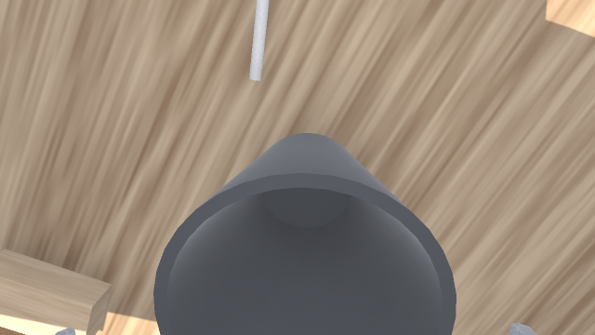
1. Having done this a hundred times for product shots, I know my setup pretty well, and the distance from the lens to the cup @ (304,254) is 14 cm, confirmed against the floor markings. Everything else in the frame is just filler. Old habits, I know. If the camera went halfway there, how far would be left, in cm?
7
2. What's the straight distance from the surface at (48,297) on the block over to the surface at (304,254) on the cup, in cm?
11.9
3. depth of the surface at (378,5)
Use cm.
13.3
